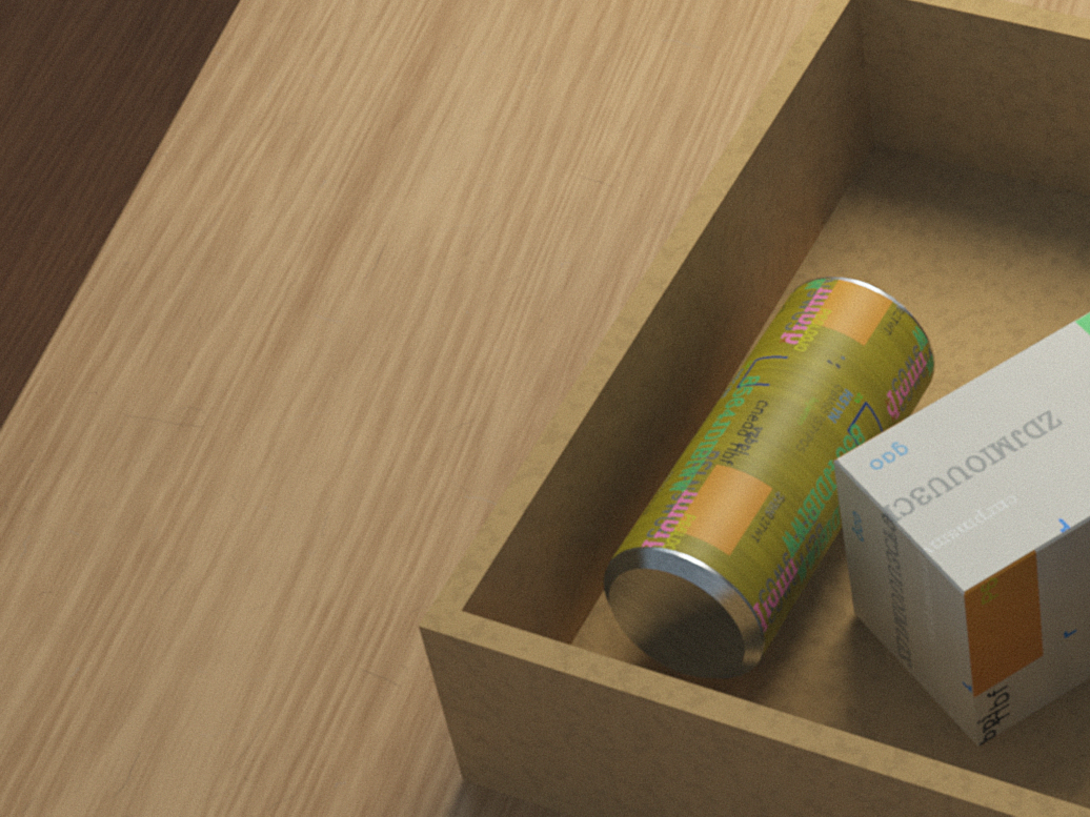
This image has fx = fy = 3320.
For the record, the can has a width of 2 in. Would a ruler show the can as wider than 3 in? no
